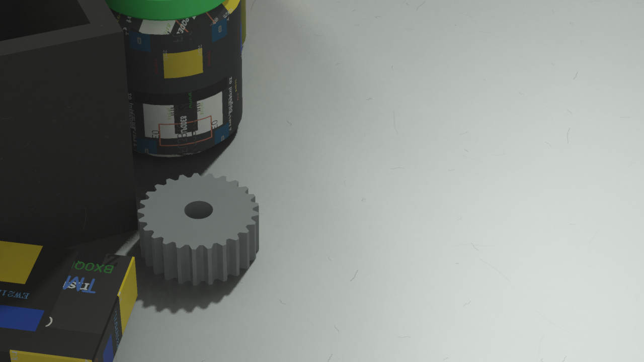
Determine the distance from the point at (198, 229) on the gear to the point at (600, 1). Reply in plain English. I'd say 14.3 inches.
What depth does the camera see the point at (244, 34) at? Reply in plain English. The point at (244, 34) sits about 33.3 inches away.
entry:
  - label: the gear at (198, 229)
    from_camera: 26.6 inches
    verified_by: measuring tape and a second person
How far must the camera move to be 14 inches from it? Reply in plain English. That comes to 12.6 inches.
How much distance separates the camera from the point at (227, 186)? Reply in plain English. It's 27.7 inches away.
